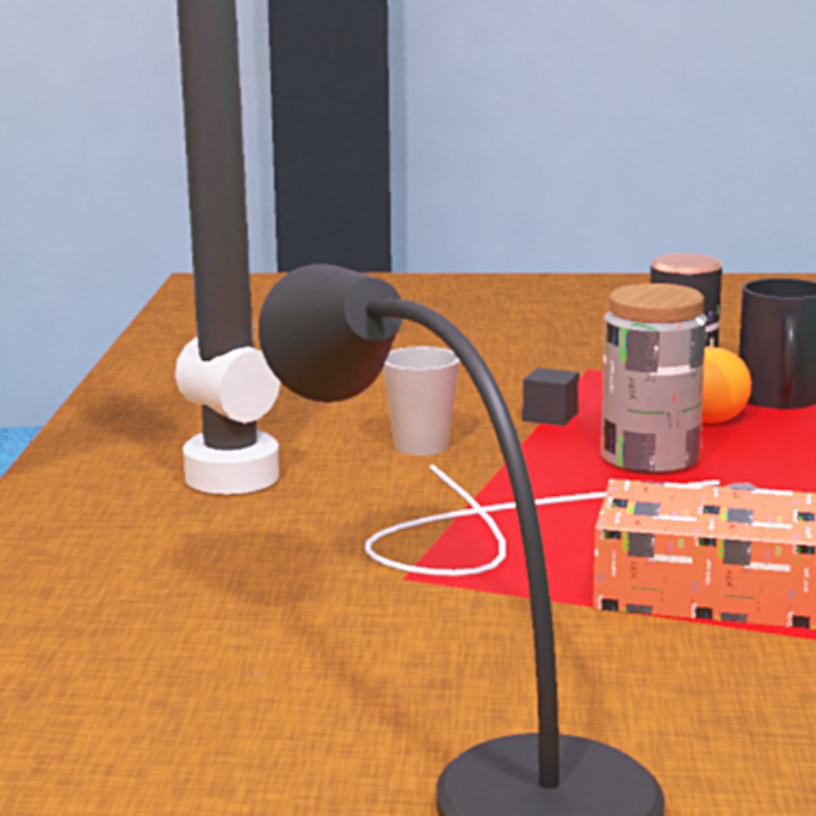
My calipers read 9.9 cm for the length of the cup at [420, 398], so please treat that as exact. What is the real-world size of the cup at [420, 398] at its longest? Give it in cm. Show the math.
Actual span ≈ 9.9 cm (from the question)
So the length is 9.9 cm.
